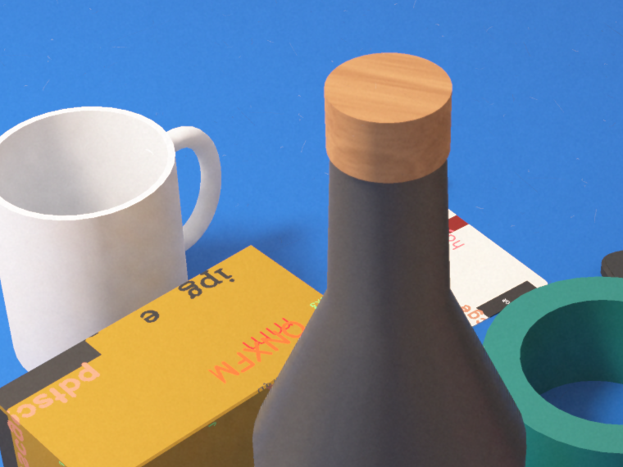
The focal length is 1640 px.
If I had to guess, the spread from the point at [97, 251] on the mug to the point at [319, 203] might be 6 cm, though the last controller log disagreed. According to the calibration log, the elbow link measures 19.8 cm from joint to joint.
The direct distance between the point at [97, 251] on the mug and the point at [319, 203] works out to 18.3 cm.
